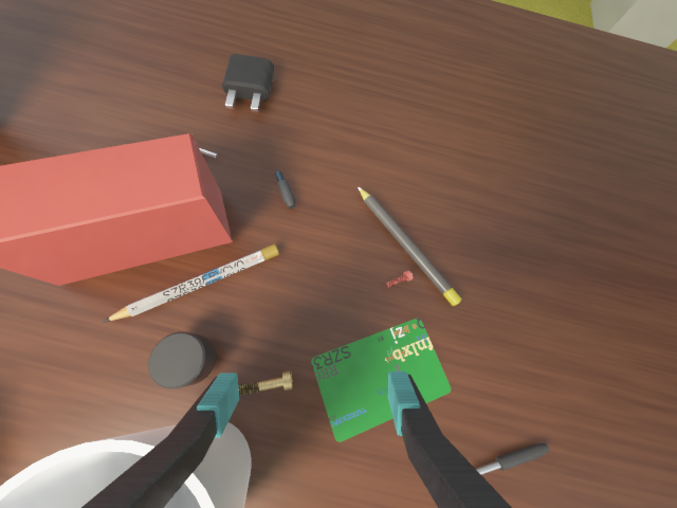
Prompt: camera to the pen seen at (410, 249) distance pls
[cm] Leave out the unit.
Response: 22.7

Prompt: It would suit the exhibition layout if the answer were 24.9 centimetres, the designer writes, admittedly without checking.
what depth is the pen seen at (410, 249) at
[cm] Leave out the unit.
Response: 22.7

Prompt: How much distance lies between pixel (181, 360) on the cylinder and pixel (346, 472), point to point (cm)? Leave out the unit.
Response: 12.2

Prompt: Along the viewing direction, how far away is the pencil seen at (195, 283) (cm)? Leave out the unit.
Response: 20

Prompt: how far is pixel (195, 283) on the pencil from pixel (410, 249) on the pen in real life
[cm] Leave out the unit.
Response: 16

